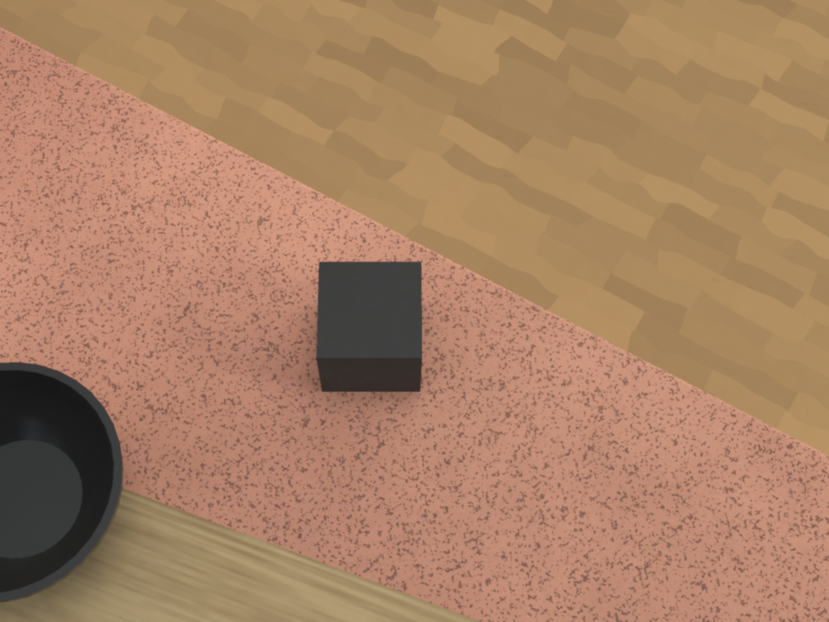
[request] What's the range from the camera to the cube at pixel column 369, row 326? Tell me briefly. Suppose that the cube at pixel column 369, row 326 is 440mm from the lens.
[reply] Based on your figure, 440mm.
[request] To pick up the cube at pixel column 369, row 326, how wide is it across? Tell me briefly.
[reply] 37mm wide.
